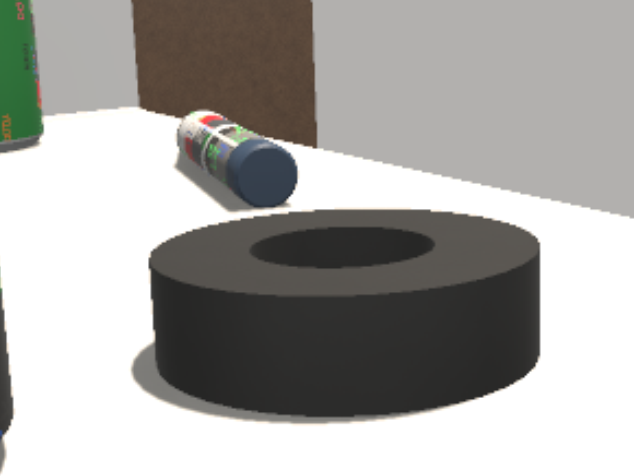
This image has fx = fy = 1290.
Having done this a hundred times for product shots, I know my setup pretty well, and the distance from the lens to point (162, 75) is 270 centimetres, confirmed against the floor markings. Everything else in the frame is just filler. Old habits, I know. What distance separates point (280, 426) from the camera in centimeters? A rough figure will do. ~17 centimetres
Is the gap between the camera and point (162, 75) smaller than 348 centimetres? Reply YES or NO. YES
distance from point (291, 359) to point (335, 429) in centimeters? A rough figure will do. ~1 centimetre
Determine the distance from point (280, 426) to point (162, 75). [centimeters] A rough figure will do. ~258 centimetres
